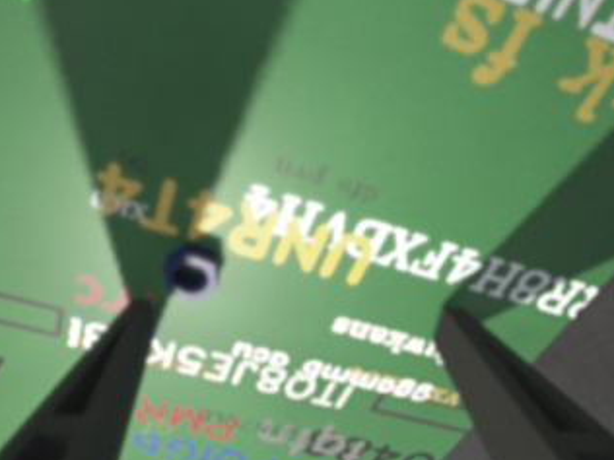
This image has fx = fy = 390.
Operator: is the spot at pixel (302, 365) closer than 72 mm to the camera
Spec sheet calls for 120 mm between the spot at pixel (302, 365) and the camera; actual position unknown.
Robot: No
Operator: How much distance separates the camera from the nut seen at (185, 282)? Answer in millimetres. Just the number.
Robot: 73
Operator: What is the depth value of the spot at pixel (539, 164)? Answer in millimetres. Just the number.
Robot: 73
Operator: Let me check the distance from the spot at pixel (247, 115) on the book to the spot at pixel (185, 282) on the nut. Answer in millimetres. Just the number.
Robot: 35
